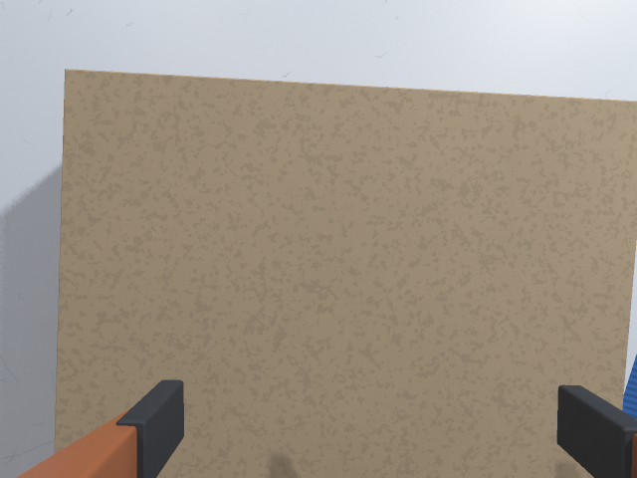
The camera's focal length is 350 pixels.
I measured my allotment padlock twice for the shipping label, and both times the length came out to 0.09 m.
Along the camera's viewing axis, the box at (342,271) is 0.15 m out.
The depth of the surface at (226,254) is 0.15 m.
